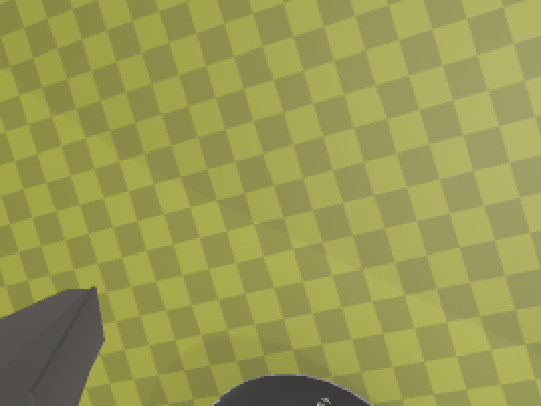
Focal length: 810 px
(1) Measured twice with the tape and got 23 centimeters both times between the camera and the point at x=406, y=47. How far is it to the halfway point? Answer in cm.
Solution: That comes to 11.5 centimeters.
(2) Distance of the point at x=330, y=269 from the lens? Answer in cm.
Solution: The camera is 25.8 centimeters from the point at x=330, y=269.
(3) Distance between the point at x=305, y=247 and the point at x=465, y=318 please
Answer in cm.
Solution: Straight line: 5.4 centimeters.
